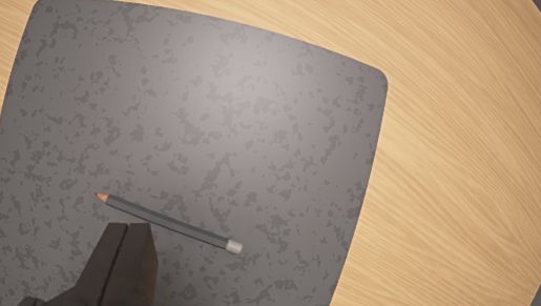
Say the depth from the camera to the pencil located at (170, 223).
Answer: 0.19 meters
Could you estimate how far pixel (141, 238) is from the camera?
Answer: 0.09 meters
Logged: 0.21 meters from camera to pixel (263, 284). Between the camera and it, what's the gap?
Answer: 0.21 meters
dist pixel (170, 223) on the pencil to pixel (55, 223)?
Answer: 0.09 meters
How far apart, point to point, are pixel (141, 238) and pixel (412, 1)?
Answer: 0.28 meters
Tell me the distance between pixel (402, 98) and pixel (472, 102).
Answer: 0.09 meters
